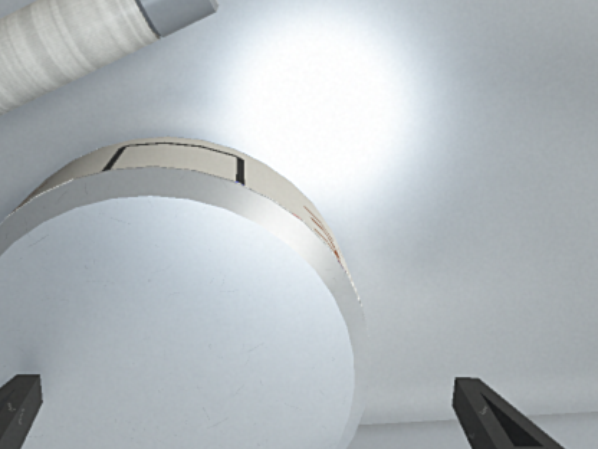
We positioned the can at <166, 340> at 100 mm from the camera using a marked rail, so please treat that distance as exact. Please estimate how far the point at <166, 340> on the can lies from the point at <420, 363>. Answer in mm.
approximately 60 mm
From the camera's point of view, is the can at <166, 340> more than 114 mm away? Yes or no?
no
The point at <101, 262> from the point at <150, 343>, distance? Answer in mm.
approximately 15 mm
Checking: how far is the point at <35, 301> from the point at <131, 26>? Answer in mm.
approximately 44 mm
